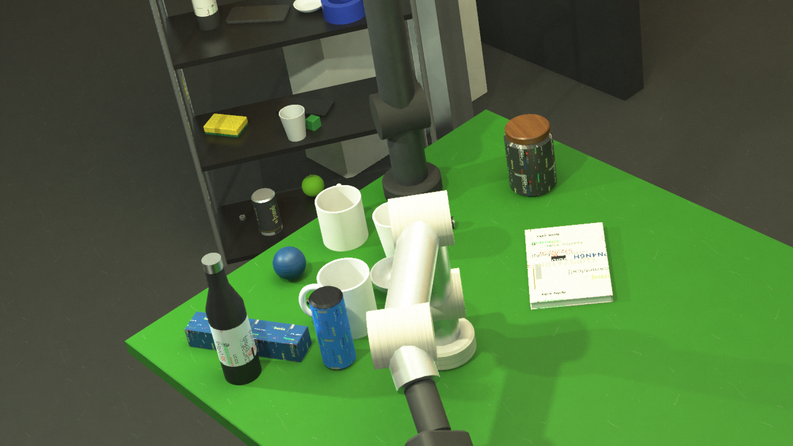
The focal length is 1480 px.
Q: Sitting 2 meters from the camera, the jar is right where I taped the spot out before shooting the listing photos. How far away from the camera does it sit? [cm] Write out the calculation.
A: Distance from the camera ≈ 200.0 cm (as stated)
No estimate is needed, so the answer is 200.0 cm.
